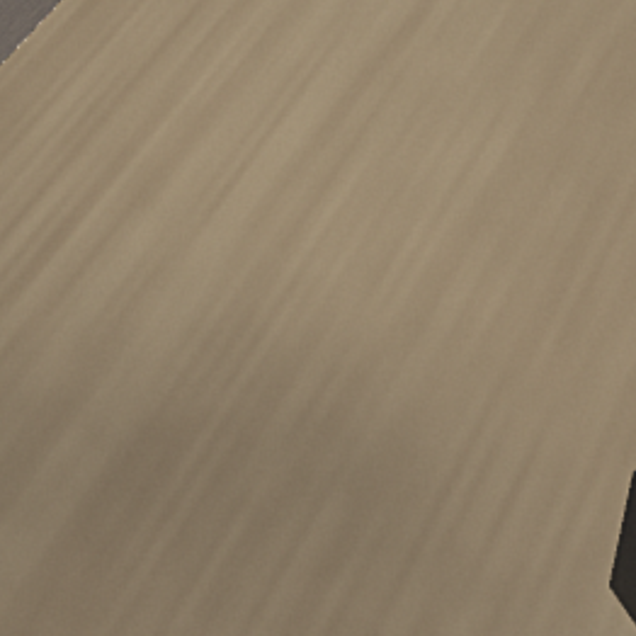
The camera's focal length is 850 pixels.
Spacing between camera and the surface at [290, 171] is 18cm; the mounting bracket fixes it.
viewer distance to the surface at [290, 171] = 18cm.
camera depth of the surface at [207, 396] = 15.7cm.
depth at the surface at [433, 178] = 18cm.
